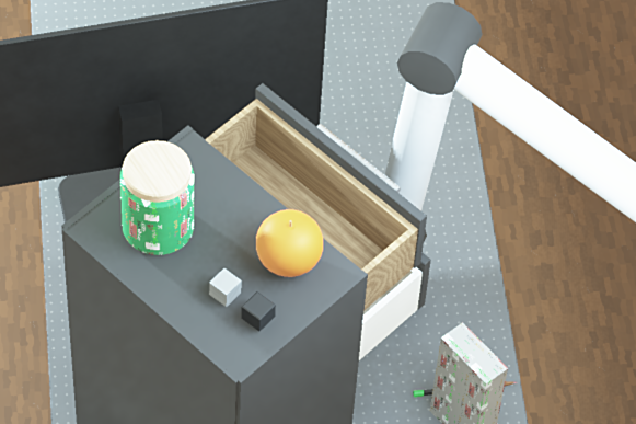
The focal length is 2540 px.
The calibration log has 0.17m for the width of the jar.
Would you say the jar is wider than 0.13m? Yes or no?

yes

